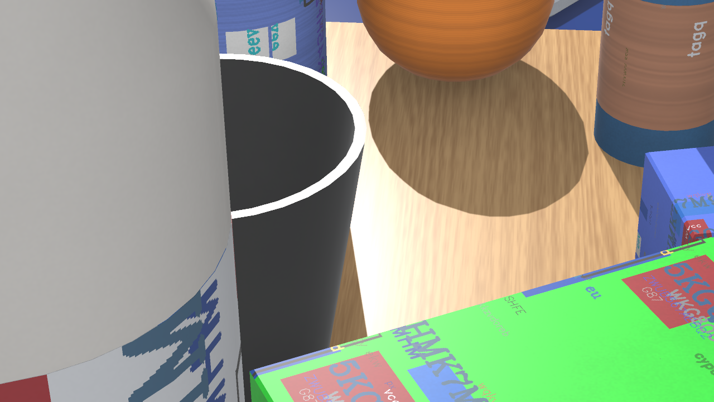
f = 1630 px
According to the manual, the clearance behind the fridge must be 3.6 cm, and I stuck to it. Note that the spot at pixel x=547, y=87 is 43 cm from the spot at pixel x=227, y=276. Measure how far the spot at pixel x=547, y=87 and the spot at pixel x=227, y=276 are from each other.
43 cm
